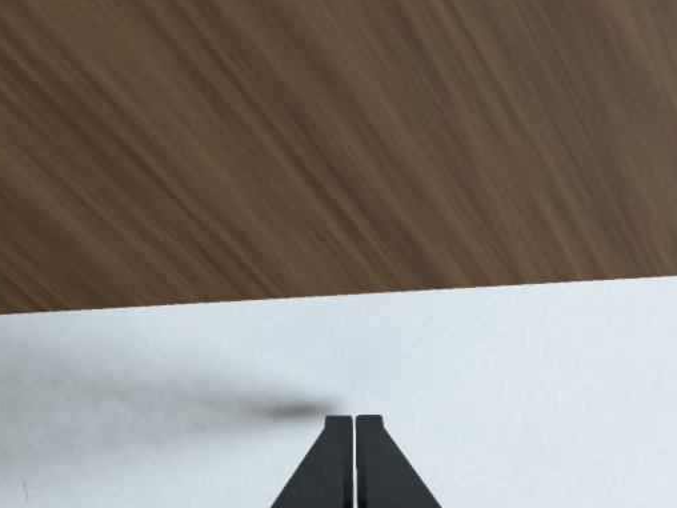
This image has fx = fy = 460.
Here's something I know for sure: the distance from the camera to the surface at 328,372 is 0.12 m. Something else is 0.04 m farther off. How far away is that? 0.16 m
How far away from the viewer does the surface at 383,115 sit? 0.094 m
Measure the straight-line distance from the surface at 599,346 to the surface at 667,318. 0.018 m
